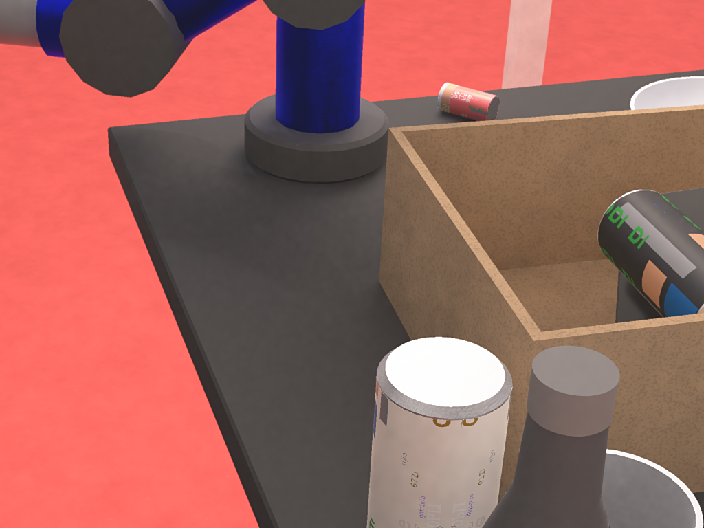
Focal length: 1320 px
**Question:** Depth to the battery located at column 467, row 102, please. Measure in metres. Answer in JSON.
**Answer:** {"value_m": 1.18}

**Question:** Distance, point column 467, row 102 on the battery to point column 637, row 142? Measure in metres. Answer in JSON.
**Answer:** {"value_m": 0.271}

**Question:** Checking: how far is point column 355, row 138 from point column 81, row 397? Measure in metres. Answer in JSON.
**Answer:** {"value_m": 1.158}

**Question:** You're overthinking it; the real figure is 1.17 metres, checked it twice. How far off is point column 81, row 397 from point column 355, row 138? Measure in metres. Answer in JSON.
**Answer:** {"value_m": 1.17}

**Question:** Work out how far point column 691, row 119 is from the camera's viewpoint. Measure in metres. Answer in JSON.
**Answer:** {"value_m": 0.947}

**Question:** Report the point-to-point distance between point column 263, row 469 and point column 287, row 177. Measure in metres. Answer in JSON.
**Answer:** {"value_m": 0.366}

